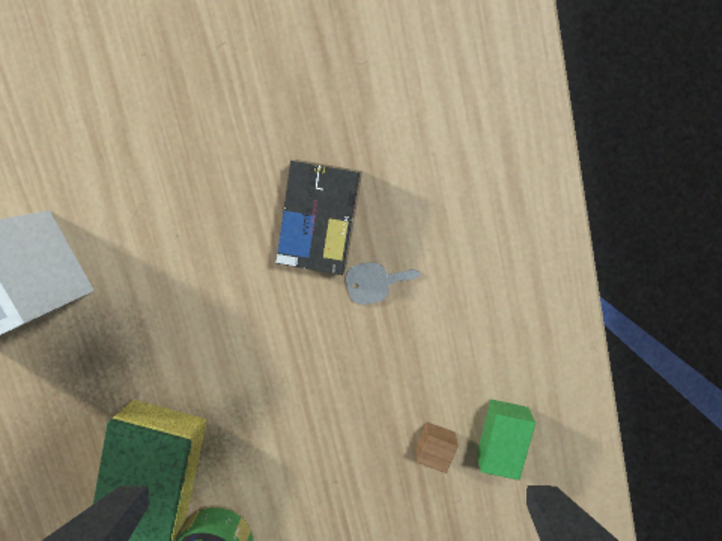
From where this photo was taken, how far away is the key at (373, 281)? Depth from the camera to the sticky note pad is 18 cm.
39.5 cm

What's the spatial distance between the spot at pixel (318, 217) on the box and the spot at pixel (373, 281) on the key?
6 cm

